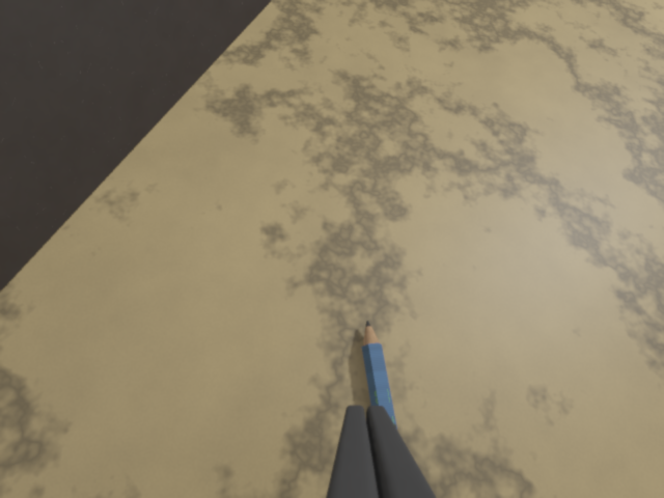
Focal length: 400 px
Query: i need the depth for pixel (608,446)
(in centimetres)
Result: It's 15.8 cm away.
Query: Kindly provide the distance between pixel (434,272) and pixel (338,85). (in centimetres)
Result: roughly 13 cm
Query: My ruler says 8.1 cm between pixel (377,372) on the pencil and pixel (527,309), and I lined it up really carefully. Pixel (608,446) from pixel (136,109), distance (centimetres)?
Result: I get 77.1 cm.
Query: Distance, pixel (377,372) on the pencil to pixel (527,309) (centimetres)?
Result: Straight line: 8.1 cm.
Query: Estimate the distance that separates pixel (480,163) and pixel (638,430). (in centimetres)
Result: Straight line: 14.3 cm.
